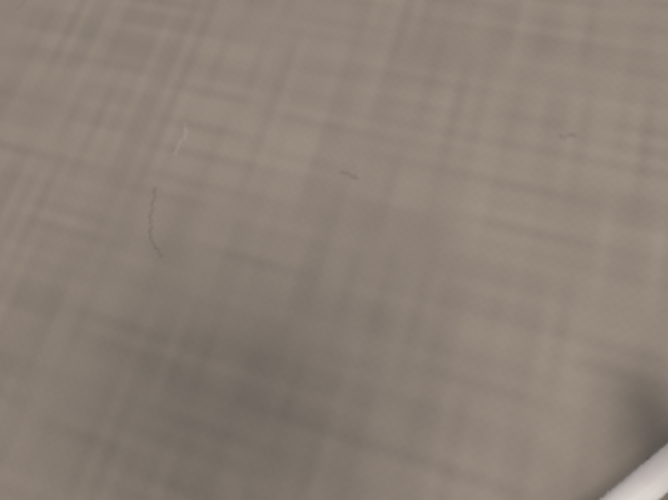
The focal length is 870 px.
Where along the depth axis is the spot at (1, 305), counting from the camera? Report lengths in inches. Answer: 6.2
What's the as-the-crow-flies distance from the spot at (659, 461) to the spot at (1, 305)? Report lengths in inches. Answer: 4.4
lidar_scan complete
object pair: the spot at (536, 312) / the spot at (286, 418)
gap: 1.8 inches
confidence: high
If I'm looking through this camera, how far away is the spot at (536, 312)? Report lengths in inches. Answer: 6.2
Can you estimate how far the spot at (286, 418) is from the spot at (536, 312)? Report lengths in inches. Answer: 1.8
